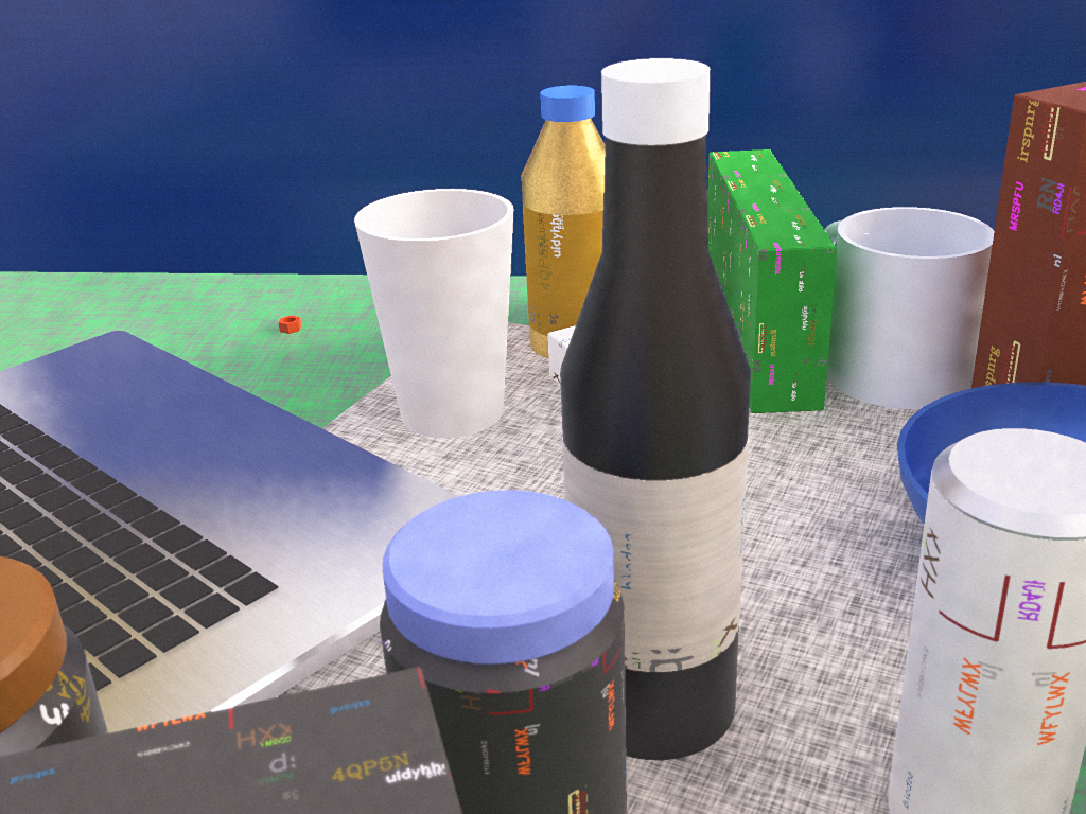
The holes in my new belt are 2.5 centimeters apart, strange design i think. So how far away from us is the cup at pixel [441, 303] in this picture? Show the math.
Actual size ≈ 13.2 cm
Edges: (433, 190), (433, 437)
Size in pixels = 437 - 190 = 247 px
Focal length ≈ 1160 px
Depth = focal length × actual size / size in pixels = 1160 × 13.2 / 247 = 62.0 cm
